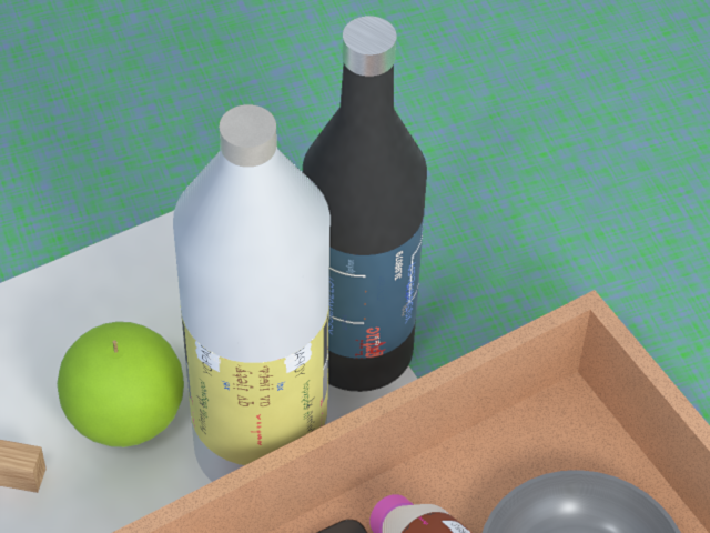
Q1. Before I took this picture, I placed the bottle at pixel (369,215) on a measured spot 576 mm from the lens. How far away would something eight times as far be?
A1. 4608 mm

